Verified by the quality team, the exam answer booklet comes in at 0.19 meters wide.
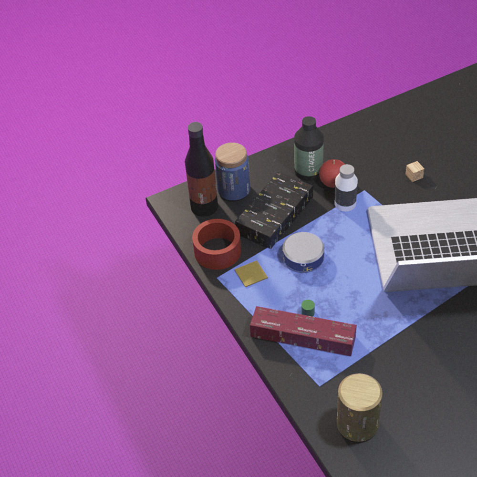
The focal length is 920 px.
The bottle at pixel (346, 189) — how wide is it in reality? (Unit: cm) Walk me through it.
Depth ~ 194.1 cm
Endpoints: (335, 187), (357, 188)
Span in pixels = sqrt((357 - 335)**2 + (188 - 187)**2) = 22 px
True span = depth * span in pixels / focal length = 194.1 * 22 / 920 = 4.6 cm
